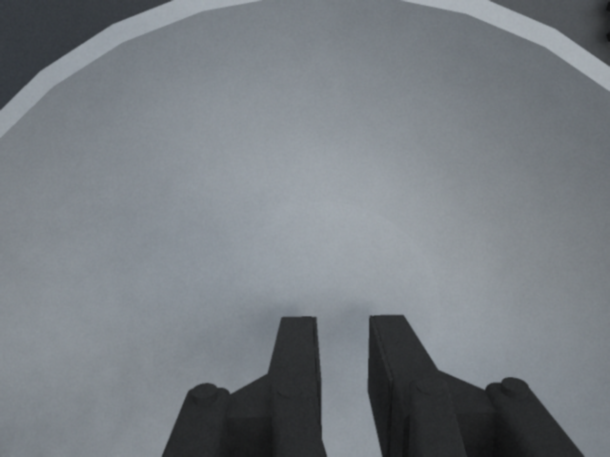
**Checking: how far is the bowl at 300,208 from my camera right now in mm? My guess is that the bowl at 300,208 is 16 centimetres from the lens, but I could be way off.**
139

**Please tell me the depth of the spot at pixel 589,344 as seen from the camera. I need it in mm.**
128

